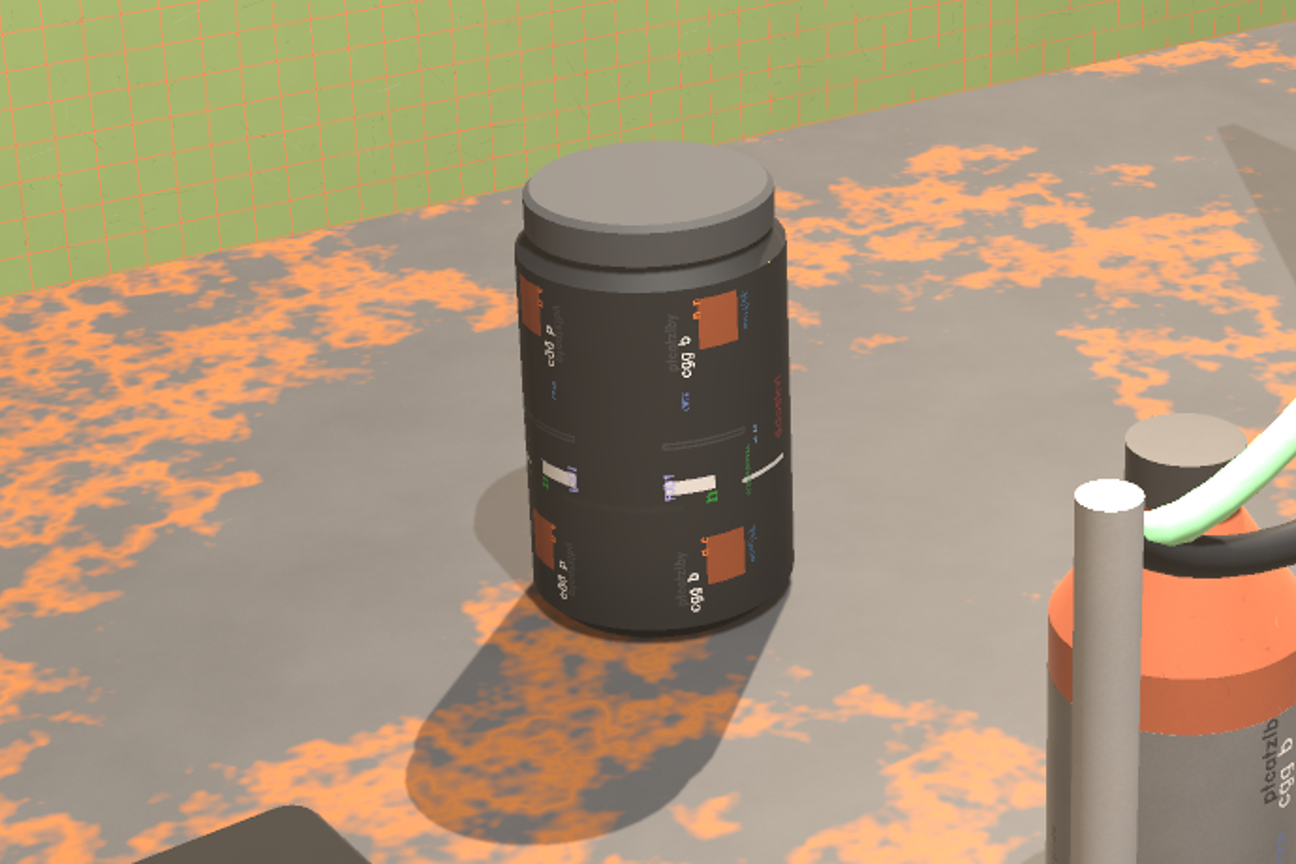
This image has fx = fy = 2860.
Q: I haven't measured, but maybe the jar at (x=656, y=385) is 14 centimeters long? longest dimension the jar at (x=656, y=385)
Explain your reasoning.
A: Depth ≈ 91.5 cm
Edge pixels: (647, 141), (662, 635)
Span in the image = √((662 − 647)² + (635 − 141)²) = 494 px
Actual span = depth × span in the image / focal length = 91.5 × 494 / 2860 = 15.8 cm
